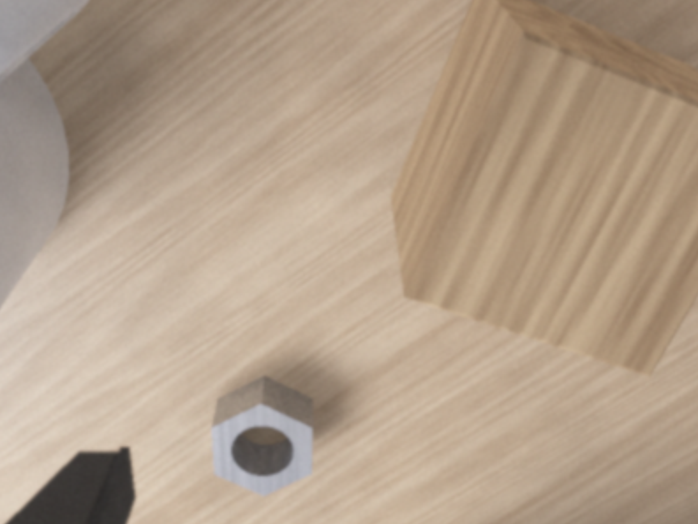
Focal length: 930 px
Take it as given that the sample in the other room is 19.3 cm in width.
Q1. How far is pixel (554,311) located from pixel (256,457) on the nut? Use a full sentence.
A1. Going straight from pixel (256,457) on the nut to pixel (554,311) covers 10.7 cm.

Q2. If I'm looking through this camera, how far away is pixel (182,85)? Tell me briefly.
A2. The distance from the camera to pixel (182,85) is 21.4 cm.

